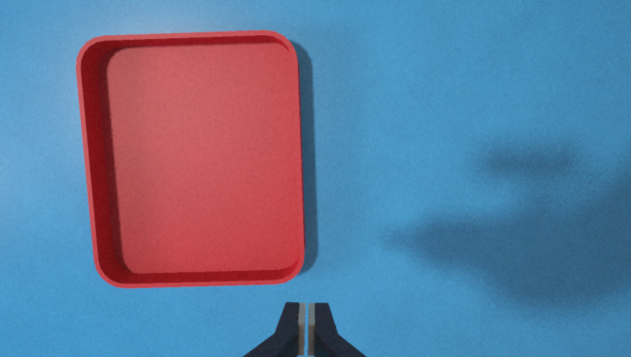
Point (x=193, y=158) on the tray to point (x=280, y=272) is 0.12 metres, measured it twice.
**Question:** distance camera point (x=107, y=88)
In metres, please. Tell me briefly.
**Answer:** 0.352 metres from the camera.

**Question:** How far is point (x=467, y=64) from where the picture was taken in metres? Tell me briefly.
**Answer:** 0.349 metres.

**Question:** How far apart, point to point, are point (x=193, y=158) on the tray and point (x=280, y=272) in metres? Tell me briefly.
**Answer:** Using the given value, 0.12 metres.

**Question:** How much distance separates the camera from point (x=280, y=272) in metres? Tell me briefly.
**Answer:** The camera is 0.359 metres from point (x=280, y=272).

